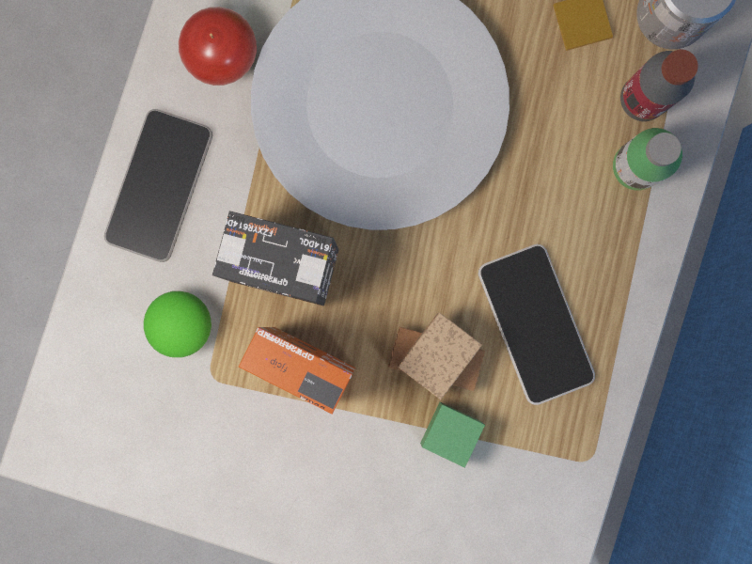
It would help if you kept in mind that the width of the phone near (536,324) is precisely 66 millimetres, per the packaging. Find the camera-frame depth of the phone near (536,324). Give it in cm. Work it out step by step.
Physical size = 6.6 cm (from the question)
Opposite edges: (503, 337), (569, 311)
Size in pixels = √((569 - 503)² + (337 - 311)²) = 71 px
Focal length ≈ 1160 px
Depth = focal length × physical size / size in pixels = 1160 × 6.6 / 71 = 107.8 cm
